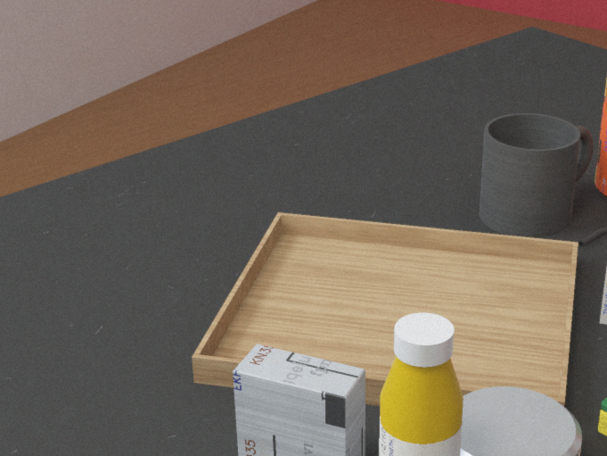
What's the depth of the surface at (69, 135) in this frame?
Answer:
3324 millimetres.
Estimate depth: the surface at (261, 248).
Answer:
886 millimetres.
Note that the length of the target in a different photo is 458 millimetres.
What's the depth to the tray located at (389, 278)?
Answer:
874 millimetres.
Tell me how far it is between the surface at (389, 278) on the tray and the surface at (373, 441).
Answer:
197 millimetres.
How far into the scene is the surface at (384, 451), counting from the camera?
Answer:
587 millimetres.
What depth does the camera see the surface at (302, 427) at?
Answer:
633 millimetres.
